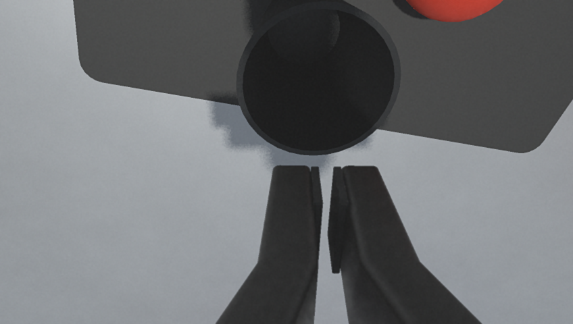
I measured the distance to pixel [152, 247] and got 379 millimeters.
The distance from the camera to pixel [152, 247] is 379 millimeters.
